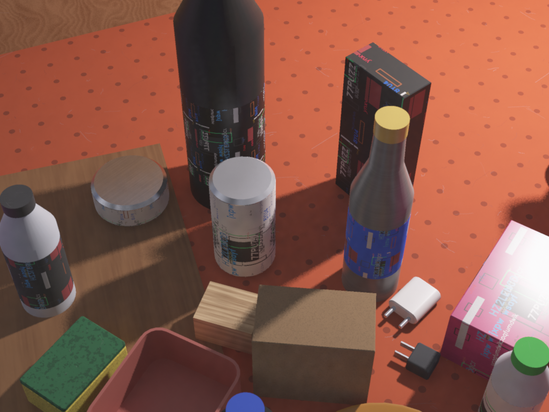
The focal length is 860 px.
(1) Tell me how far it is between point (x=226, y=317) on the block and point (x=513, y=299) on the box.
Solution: 273 millimetres
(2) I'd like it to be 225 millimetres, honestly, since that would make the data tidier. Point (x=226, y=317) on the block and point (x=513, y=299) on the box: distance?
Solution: 273 millimetres
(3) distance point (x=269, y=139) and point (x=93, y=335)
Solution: 355 millimetres
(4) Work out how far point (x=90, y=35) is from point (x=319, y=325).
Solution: 626 millimetres
